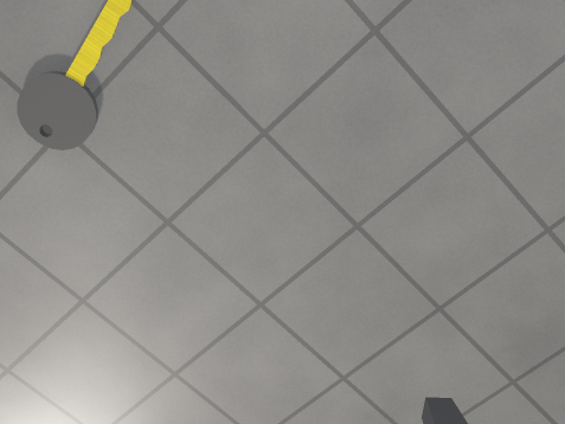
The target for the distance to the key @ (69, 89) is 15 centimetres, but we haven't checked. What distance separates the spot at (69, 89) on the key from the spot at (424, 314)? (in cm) approximately 13.9 centimetres
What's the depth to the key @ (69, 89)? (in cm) approximately 18.7 centimetres
